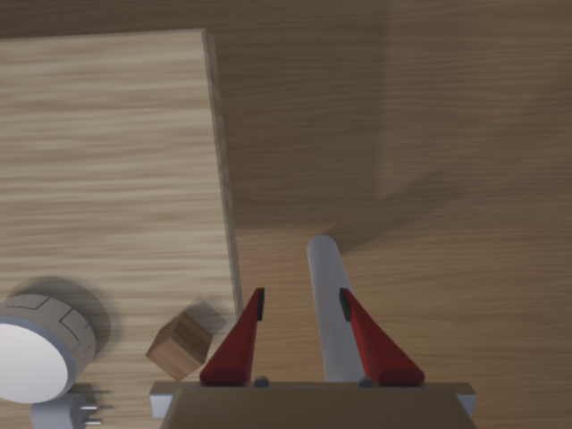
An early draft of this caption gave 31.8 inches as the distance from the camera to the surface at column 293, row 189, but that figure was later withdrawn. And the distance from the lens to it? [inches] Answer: about 33.9 inches
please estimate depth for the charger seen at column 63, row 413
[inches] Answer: about 10.5 inches
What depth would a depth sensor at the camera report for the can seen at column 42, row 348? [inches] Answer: about 8.9 inches
